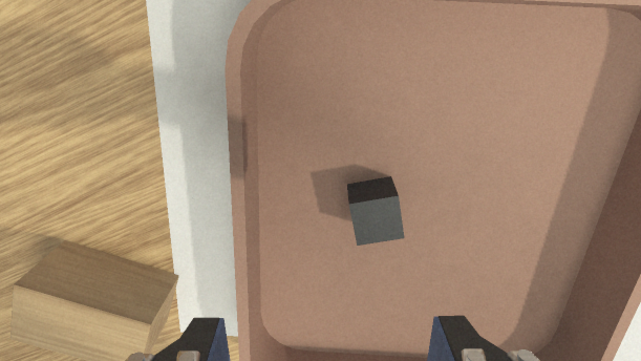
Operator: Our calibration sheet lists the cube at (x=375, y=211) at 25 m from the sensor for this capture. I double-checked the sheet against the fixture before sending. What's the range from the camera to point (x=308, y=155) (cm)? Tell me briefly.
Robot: About 26.7 cm.
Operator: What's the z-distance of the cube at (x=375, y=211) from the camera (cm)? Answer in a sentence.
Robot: About 24.7 cm, going by the photo. Is 25 m a typo?
